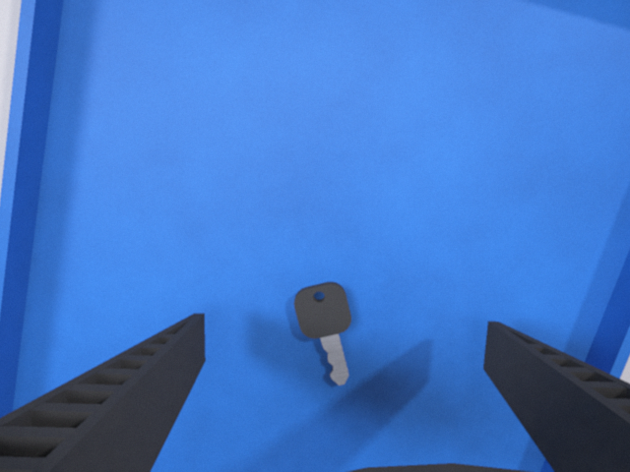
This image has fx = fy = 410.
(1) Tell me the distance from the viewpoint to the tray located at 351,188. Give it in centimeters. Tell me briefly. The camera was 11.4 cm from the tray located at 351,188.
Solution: From what you told me, 11.4 cm.
